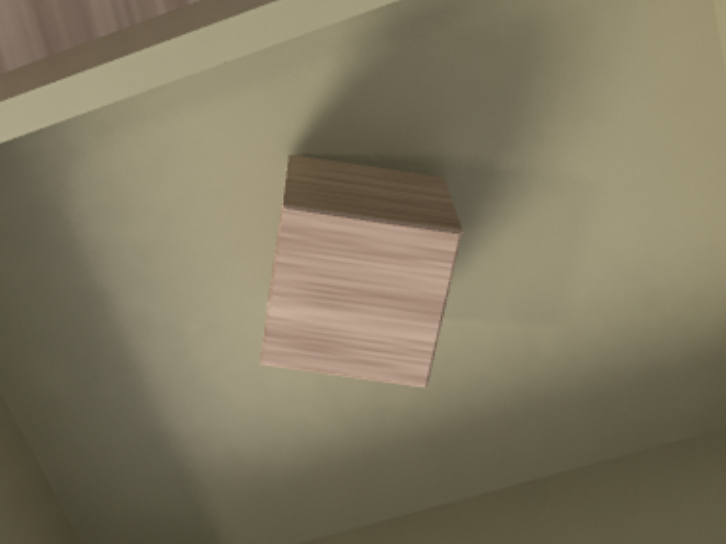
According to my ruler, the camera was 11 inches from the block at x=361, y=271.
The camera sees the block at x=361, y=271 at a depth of 11 inches.
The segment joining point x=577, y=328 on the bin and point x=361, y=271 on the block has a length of 4 inches.
